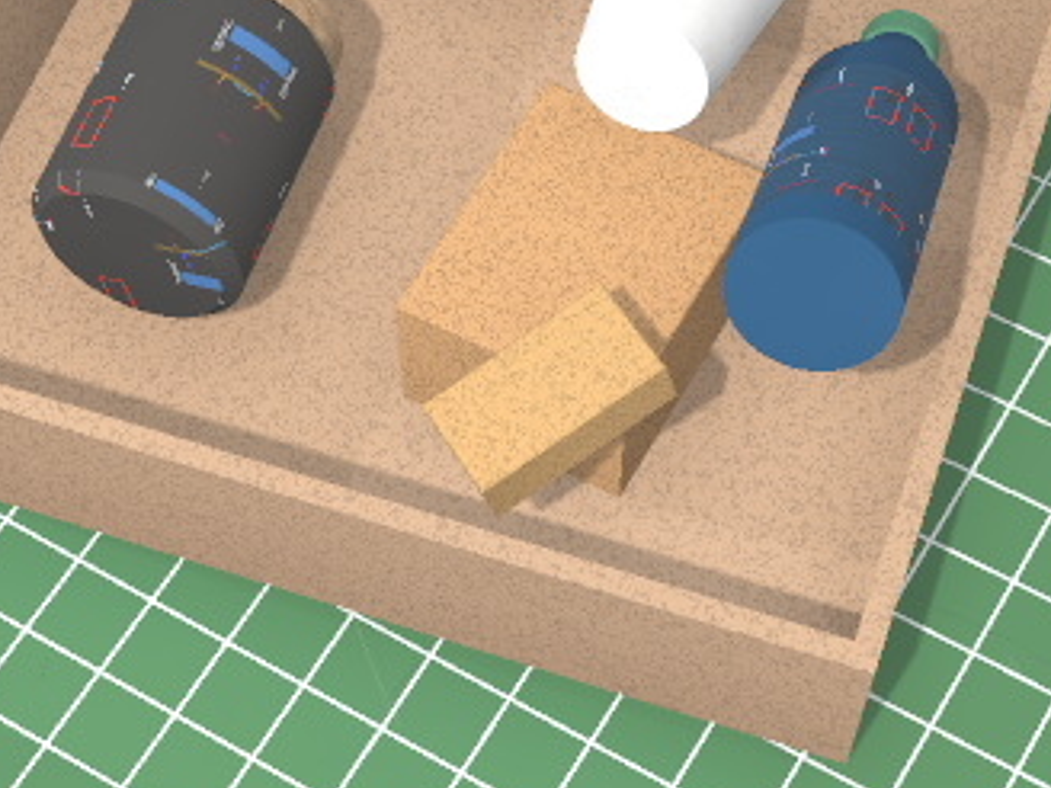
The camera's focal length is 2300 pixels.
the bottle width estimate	5.7 cm.
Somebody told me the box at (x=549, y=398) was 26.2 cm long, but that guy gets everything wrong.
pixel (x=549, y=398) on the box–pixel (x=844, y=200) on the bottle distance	11.5 cm.
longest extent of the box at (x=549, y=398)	7.4 cm.
